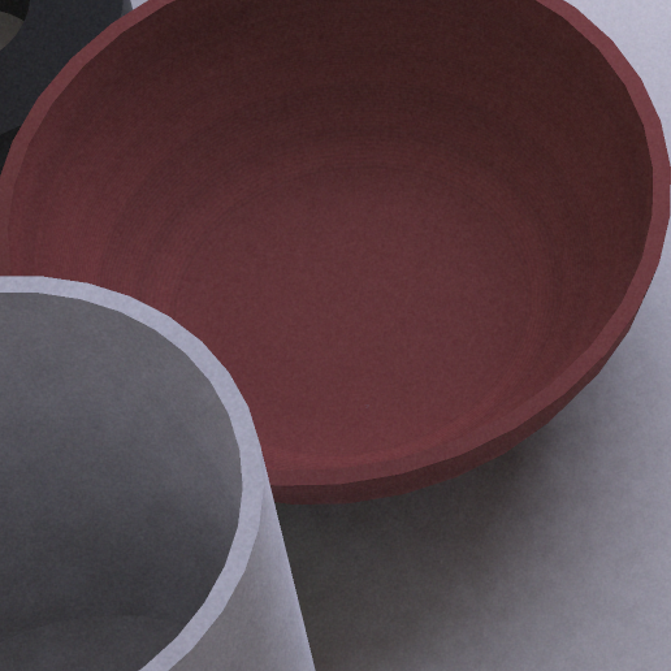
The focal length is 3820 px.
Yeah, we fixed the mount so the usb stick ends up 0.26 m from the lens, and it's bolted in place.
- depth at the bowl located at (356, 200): 0.68 m
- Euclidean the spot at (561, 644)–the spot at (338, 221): 0.1 m
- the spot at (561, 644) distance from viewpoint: 0.62 m
